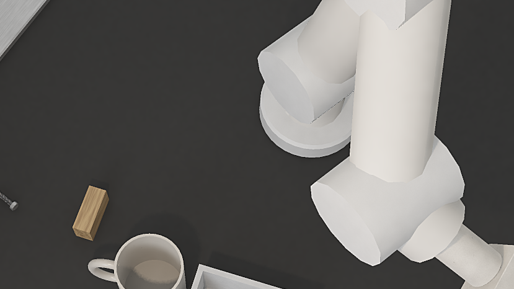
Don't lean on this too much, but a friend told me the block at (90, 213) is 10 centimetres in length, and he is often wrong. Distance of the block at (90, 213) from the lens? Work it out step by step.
Real size ≈ 6.4 cm
Opposite edges: (81, 237), (100, 189)
Size in the image = √((100 - 81)² + (237 - 189)²) = 52 px
Focal length ≈ 900 px
Depth = focal length · real size / size in the image = 900 · 6.4 / 52 = 110.8 cm
